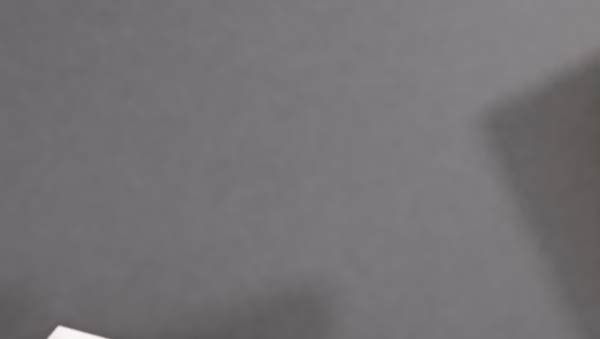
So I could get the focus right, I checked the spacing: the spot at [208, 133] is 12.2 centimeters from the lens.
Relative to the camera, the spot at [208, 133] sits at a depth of 12.2 centimeters.
